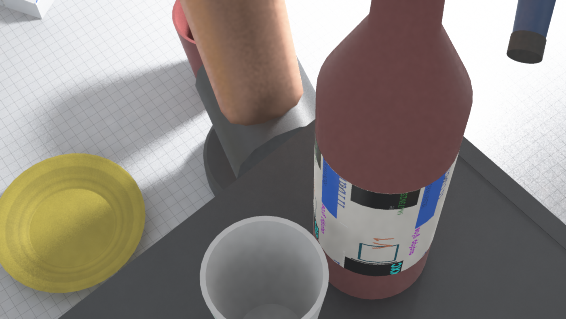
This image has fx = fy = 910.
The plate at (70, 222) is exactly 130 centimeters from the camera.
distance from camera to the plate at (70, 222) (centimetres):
130
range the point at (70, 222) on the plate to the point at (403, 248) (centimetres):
71
